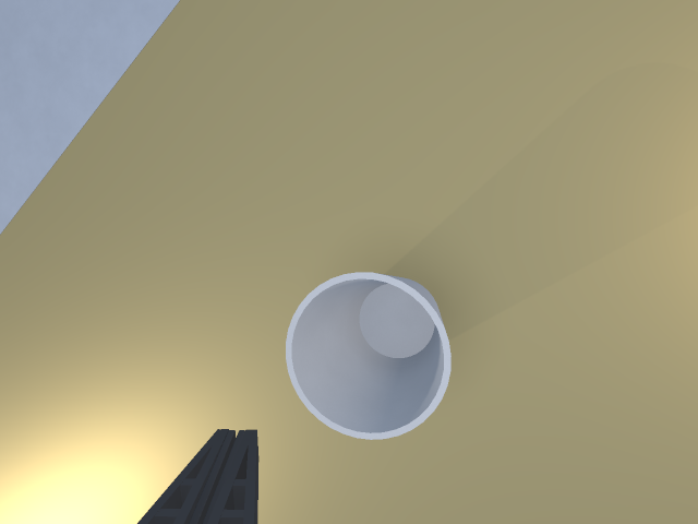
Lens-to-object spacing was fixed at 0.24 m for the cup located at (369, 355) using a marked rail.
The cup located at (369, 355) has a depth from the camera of 0.24 m.
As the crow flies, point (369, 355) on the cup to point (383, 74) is 0.14 m.
